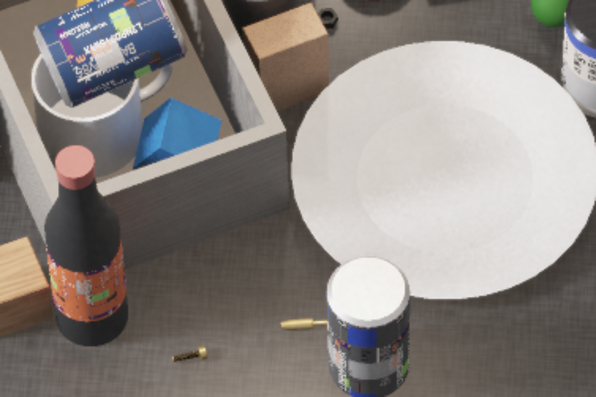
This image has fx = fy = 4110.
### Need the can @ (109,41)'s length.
Approx. 0.4 feet.

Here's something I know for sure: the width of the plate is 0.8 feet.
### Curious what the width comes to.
0.8 feet.

